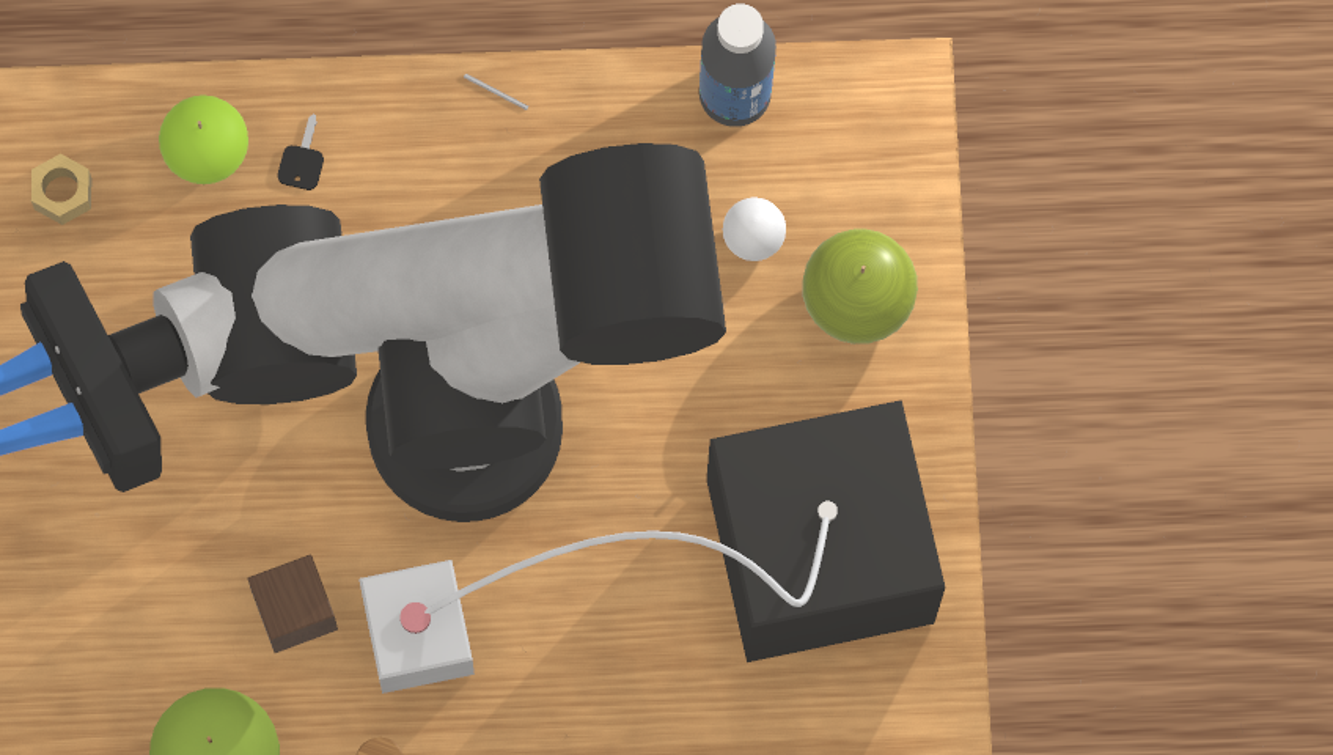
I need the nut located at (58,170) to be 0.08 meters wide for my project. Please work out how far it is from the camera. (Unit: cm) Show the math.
Physical size ≈ 3.9 cm
Opposite edges: (32, 189), (90, 189)
Size in pixels = 90 − 32 = 58 px
Focal length ≈ 4900 px
Distance = focal length × physical size ÷ size in pixels = 4900 × 3.9 ÷ 58 = 329.5 cm
